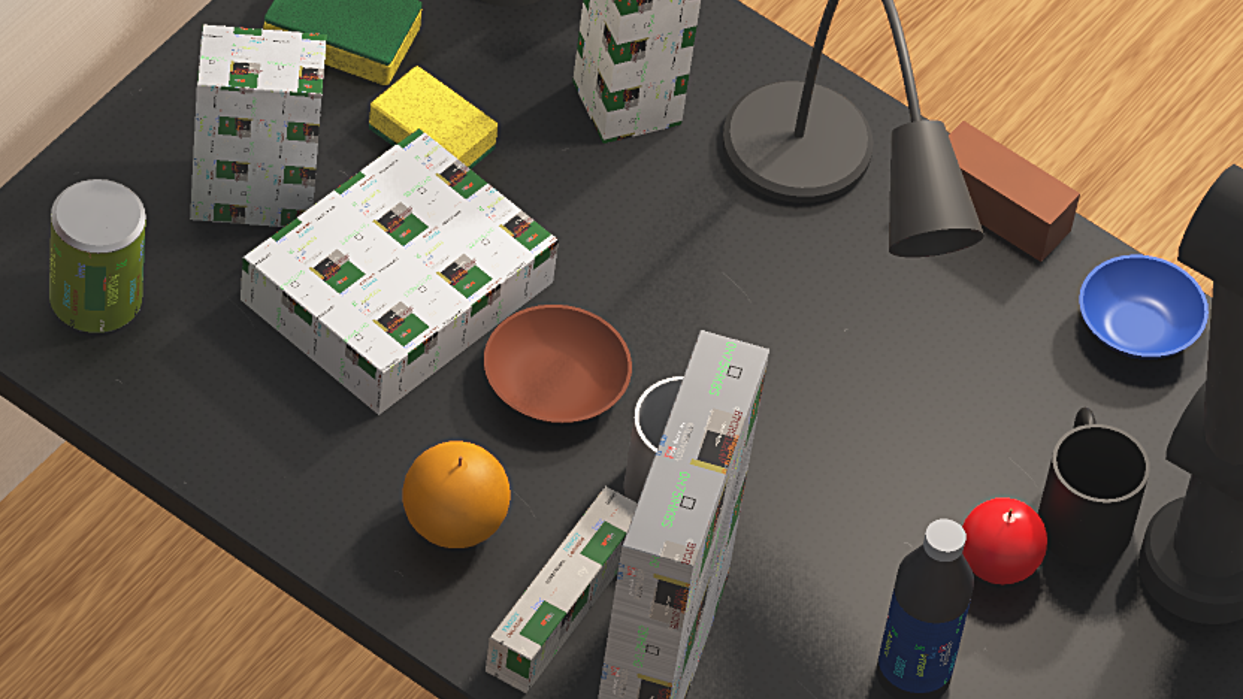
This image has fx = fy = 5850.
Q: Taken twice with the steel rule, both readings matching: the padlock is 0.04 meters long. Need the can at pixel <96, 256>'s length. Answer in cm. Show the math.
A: Depth ≈ 461.1 cm
Endpoints: (94, 332), (99, 180)
Size in the image = √((99 − 94)² + (332 − 180)²) = 152 px
Real size = depth × size in the image ÷ focal length = 461.1 × 152 ÷ 5850 = 12.0 cm
